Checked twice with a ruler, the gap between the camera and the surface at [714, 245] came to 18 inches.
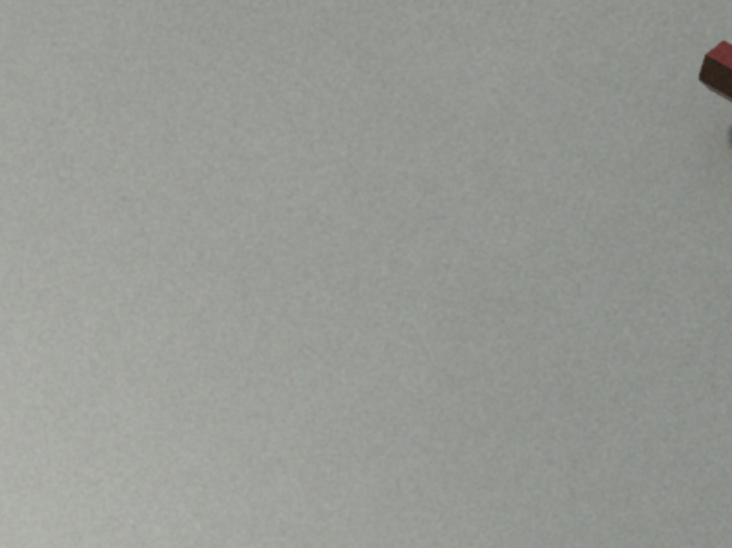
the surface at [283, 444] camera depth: 17 inches.
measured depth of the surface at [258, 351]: 18 inches.
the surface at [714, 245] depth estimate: 18 inches.
